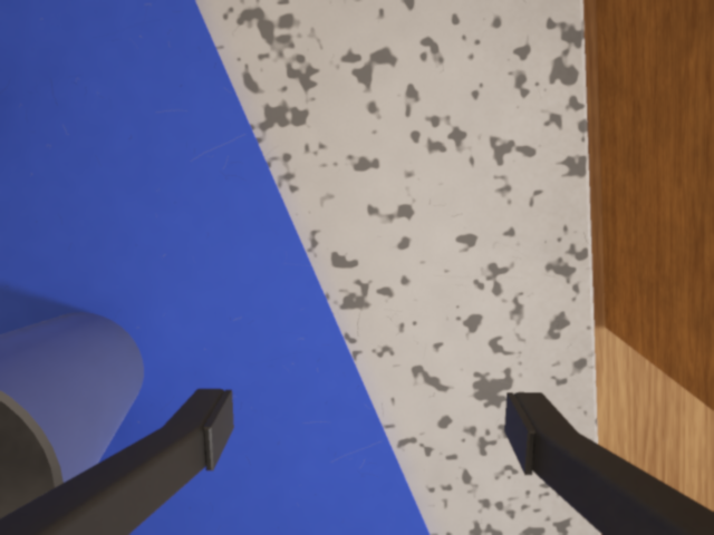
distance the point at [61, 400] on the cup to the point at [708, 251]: 670 mm
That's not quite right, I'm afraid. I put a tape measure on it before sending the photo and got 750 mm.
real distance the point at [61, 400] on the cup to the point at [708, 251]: 750 mm
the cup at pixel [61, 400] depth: 205 mm
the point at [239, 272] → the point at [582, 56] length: 192 mm
